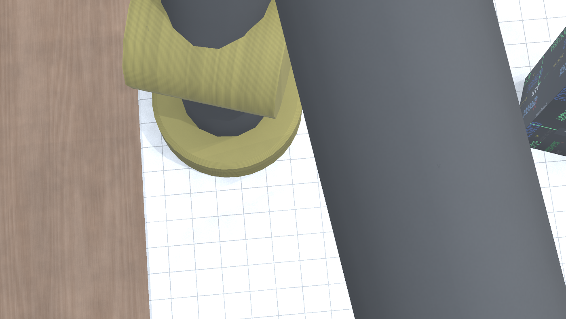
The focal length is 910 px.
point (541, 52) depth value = 29 inches
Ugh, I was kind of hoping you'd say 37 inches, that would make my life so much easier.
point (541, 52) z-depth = 29 inches
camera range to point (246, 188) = 28 inches
